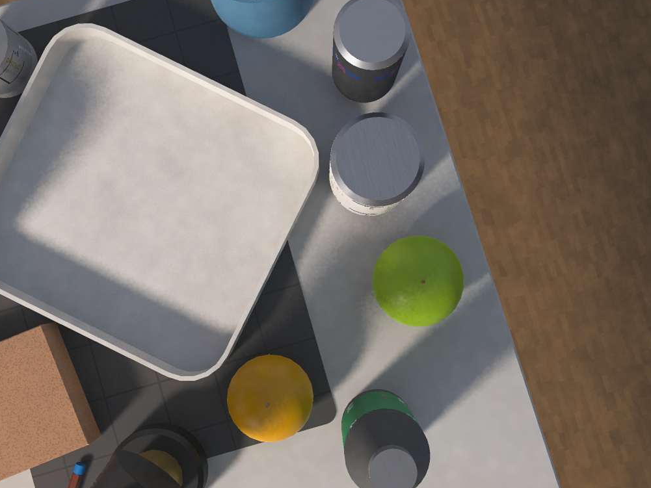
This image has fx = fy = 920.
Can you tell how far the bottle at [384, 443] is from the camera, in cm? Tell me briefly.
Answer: Close to 60.1 centimetres.
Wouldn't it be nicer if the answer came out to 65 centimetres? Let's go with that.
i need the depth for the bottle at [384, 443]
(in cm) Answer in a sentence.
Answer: It's about 60.1 centimetres away.
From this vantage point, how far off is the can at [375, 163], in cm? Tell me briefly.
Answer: Maybe 63.9 centimetres.
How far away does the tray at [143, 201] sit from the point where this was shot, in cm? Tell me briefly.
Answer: 75.6 centimetres from the camera.
